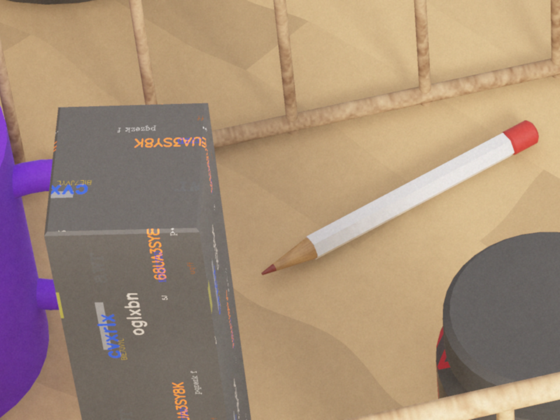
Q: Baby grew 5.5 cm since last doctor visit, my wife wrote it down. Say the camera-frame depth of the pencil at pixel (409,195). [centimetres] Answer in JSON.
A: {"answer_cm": 101.6}
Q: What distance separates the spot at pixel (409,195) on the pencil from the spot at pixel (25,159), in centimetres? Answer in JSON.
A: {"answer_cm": 13.1}
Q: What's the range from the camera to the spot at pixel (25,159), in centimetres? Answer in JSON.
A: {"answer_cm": 103.1}
